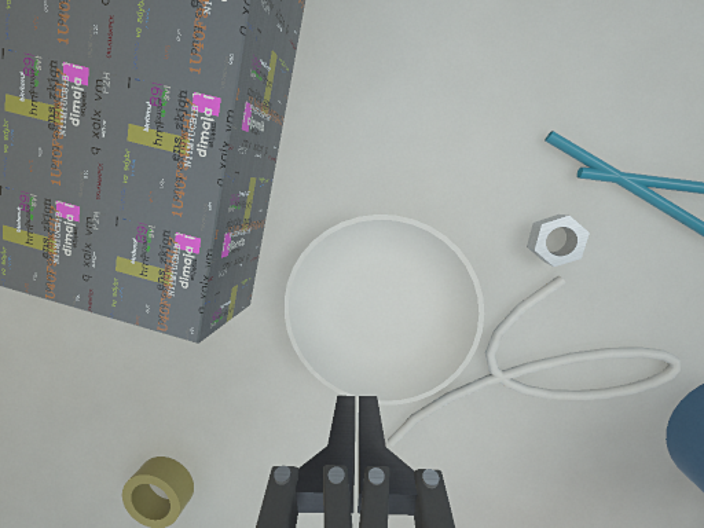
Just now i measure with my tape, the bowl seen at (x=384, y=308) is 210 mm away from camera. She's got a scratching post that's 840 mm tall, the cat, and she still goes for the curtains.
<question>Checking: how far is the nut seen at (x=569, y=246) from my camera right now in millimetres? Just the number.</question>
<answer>187</answer>
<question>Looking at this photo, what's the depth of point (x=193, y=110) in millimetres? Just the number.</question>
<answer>145</answer>
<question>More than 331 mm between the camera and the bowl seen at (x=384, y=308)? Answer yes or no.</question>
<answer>No.</answer>
